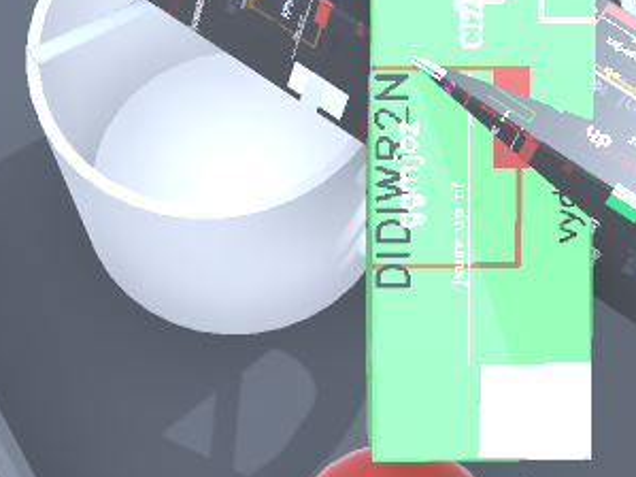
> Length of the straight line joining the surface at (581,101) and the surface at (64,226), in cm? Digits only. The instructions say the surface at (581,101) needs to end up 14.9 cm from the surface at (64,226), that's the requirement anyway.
18.3
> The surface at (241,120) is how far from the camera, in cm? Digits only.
49.5
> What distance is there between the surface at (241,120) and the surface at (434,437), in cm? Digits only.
15.7
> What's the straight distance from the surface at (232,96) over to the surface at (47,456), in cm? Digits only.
11.7
